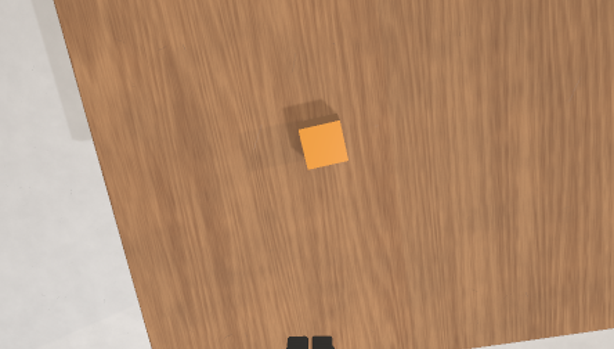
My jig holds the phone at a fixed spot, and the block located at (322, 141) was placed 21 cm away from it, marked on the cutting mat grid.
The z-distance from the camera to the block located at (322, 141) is 21 cm.
